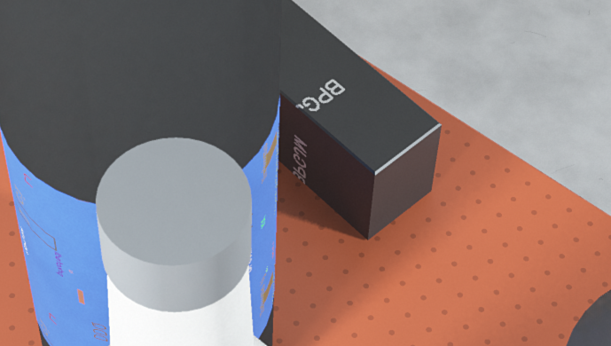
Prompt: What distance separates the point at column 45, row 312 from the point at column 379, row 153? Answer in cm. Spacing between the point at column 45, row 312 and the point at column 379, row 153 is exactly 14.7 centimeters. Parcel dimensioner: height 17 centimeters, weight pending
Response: 14.7 centimeters, going by the figure you gave.

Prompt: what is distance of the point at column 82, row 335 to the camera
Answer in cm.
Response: Depth: 57.1 centimeters.

